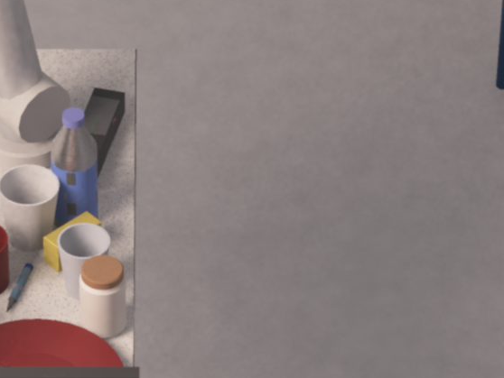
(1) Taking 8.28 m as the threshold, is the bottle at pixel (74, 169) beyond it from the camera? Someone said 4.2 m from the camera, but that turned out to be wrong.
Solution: No
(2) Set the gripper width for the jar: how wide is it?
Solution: 0.06 m
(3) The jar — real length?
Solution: 0.11 m
